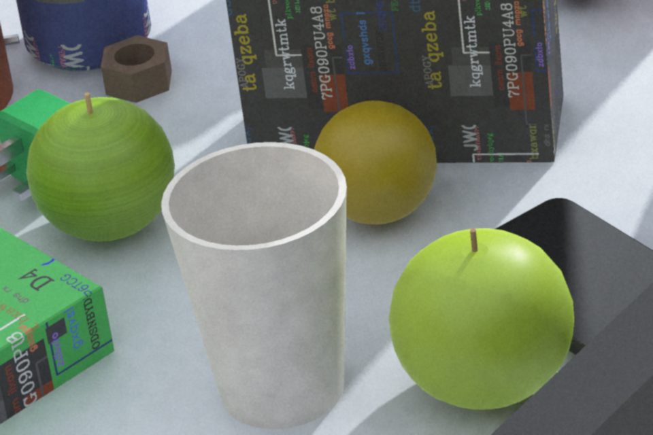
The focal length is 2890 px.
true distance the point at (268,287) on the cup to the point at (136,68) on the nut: 30 centimetres
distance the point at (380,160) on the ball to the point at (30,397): 19 centimetres
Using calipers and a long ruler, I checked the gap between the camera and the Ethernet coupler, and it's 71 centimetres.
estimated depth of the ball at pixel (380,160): 129 centimetres
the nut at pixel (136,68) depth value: 143 centimetres
